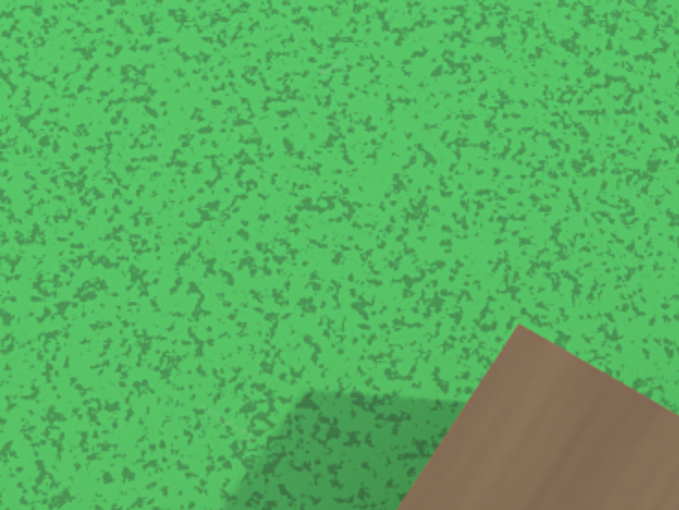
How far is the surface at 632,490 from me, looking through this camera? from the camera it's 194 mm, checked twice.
It's 194 mm.

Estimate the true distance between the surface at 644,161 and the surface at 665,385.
I get 33 mm.

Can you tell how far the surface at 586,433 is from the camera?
197 mm from the camera.

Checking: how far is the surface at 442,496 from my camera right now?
The depth is 195 mm.

